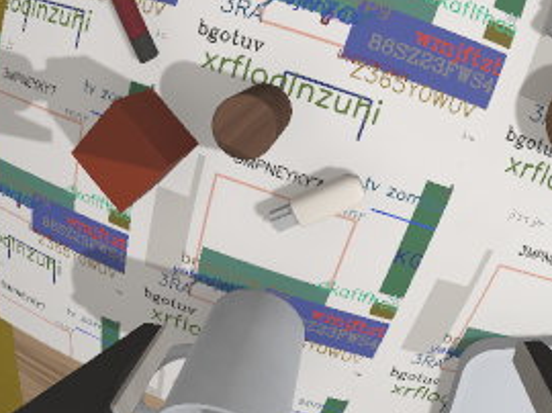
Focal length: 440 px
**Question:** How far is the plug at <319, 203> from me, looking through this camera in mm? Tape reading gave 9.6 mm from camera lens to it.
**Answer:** It looks closer to 235 mm, so I'd double-check that 9.6 mm.

